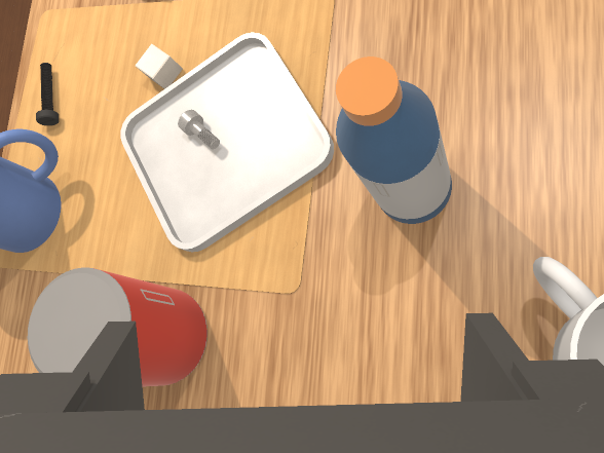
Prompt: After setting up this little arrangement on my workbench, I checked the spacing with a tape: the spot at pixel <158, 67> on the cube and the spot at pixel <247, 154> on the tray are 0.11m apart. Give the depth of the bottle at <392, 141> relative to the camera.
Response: The depth is 0.311m.

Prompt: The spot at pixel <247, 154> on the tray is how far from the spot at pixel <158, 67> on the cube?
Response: It comes to 0.11m.

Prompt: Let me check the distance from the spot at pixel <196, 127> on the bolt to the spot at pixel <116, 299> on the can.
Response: Straight line: 0.177m.

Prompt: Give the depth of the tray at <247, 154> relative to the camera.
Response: 0.491m from the camera.

